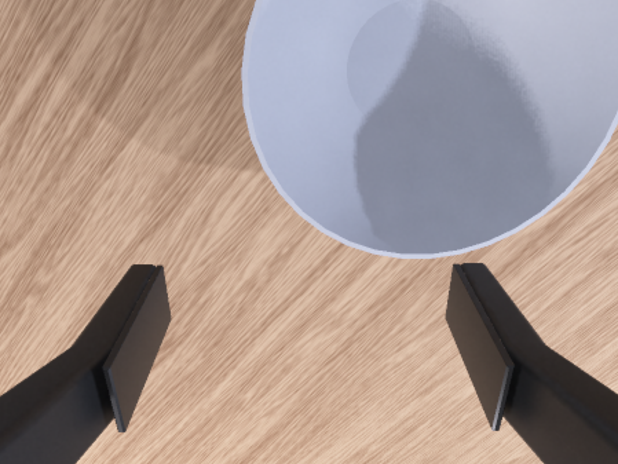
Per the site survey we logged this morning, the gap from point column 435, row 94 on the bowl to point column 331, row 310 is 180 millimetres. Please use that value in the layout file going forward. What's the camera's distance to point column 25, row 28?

About 289 millimetres

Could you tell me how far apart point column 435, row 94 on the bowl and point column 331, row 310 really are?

180 millimetres

